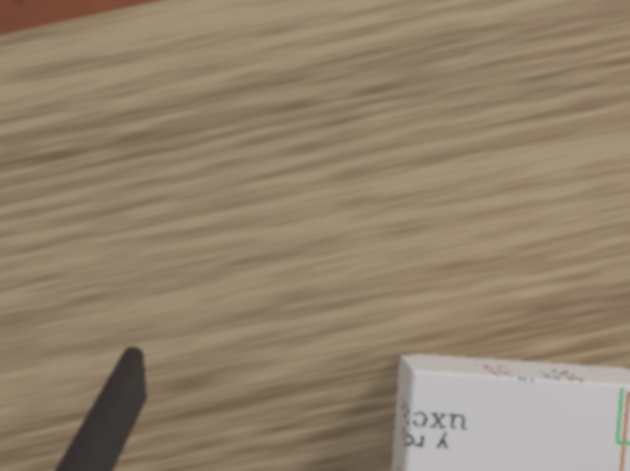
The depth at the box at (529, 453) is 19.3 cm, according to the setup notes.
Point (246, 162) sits 23 cm from the camera.
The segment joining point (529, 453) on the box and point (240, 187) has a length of 9.7 cm.
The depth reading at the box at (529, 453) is 19.3 cm.
